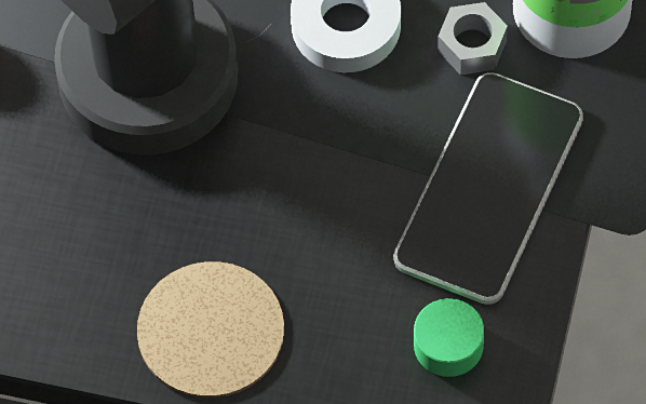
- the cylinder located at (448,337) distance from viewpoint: 205 cm
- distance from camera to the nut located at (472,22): 216 cm
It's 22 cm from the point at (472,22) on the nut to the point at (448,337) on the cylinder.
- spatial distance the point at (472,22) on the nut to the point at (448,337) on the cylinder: 22 cm
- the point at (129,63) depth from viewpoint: 202 cm
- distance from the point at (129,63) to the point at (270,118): 11 cm
